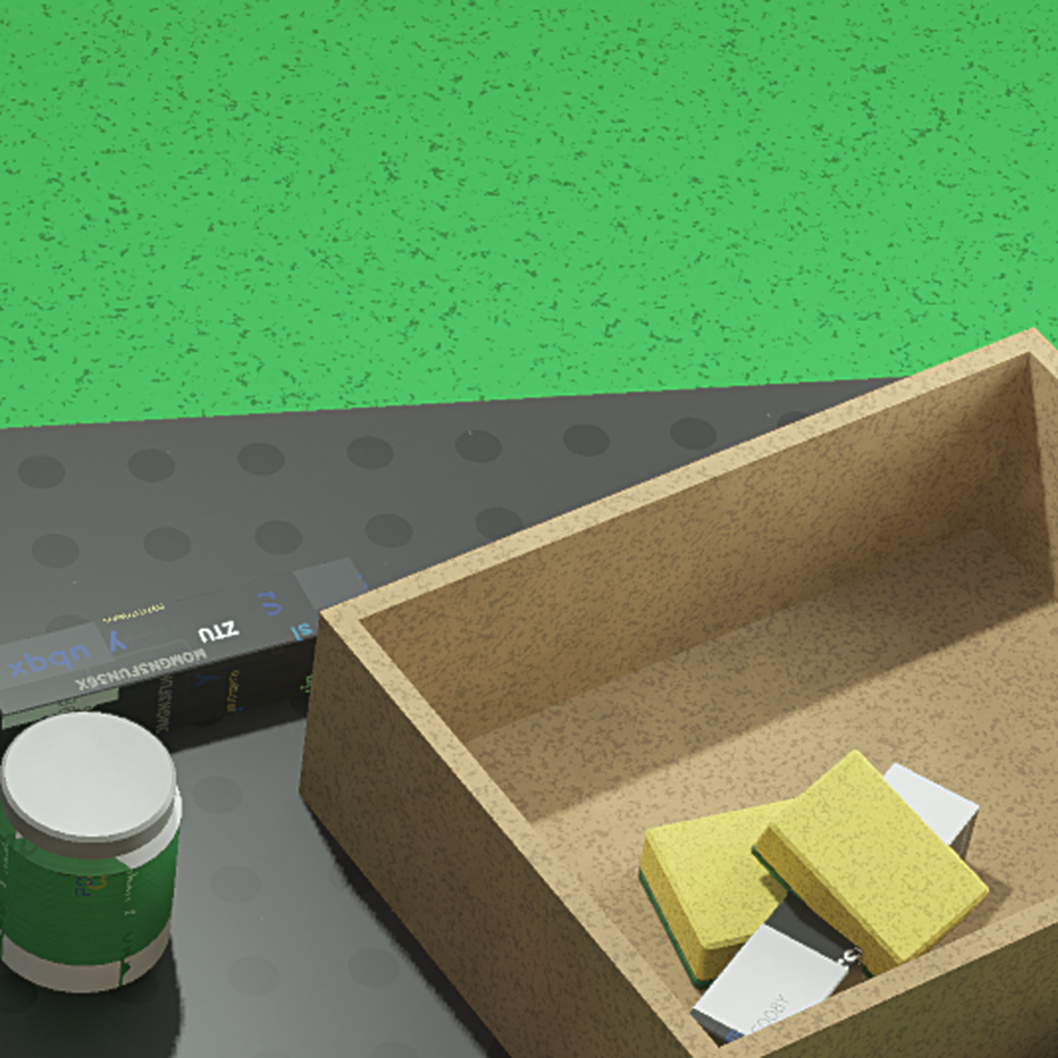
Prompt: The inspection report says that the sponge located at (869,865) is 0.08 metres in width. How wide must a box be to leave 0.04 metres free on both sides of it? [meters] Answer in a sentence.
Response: Going by the figure you gave, it's 0.16 metres.

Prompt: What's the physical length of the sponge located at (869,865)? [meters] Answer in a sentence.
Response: It's 0.11 metres long.

